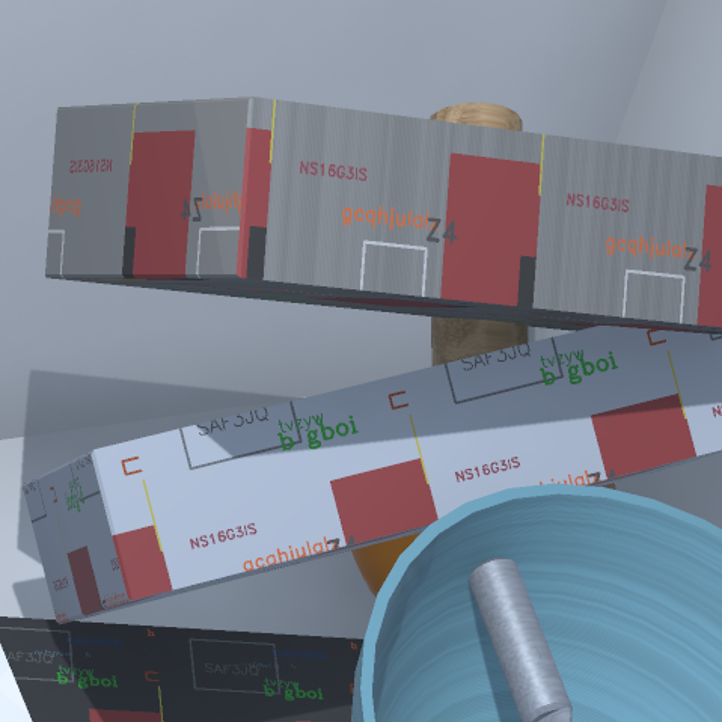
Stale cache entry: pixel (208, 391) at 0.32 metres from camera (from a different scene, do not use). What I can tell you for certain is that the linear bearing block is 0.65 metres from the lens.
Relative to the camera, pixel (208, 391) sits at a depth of 1.407 metres.
